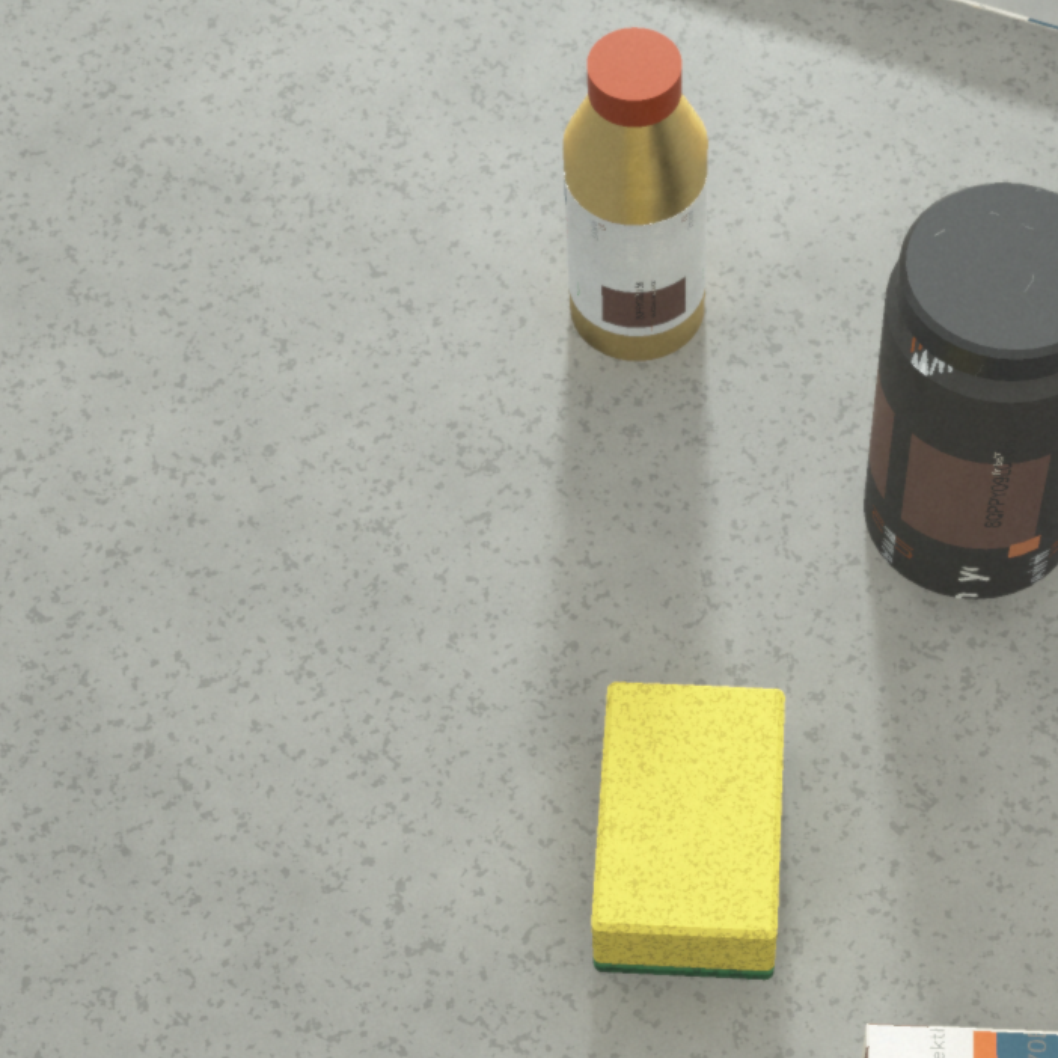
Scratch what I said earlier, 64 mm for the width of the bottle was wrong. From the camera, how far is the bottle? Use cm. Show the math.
Physical size ≈ 4.6 cm
Endpoints: (565, 194), (706, 194)
Apparent size = 706 - 565 = 141 px
Focal length ≈ 2970 px
Distance = focal length × physical size / apparent size = 2970 × 4.6 / 141 = 96.9 cm
